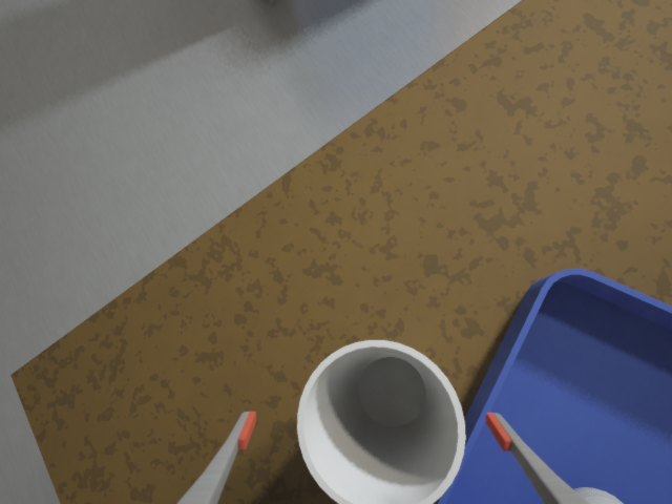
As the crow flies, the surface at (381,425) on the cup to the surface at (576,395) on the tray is 12.7 cm.
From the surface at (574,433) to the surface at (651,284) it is 11 cm.
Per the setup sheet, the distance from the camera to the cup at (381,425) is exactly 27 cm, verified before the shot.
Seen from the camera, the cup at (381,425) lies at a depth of 27 cm.
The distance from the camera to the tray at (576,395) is 25.5 cm.
